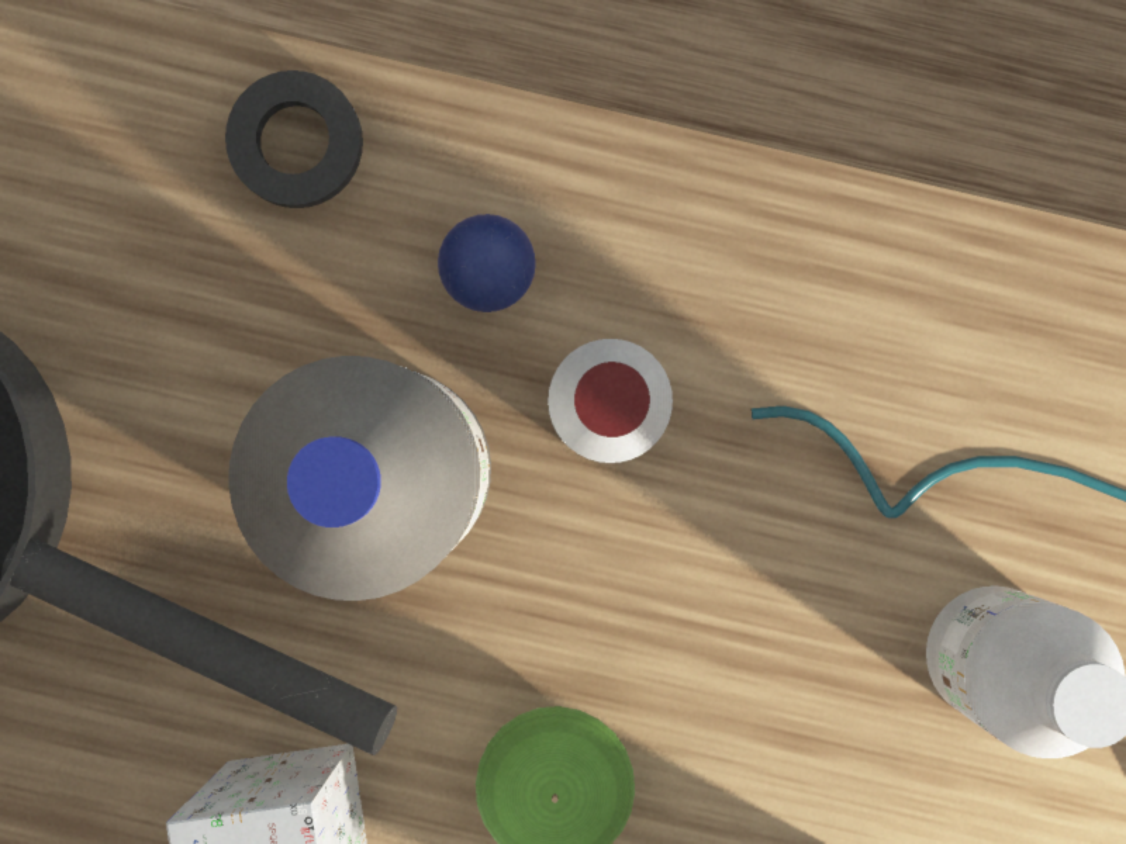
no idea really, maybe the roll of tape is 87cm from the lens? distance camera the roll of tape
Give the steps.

Real size ≈ 6.0 cm
Endpoints: (245, 90), (343, 188)
Apparent size = √((343 - 245)² + (188 - 90)²) = 139 px
Focal length ≈ 2710 px
Distance = focal length × real size / apparent size = 2710 × 6.0 / 139 = 117.0 cm
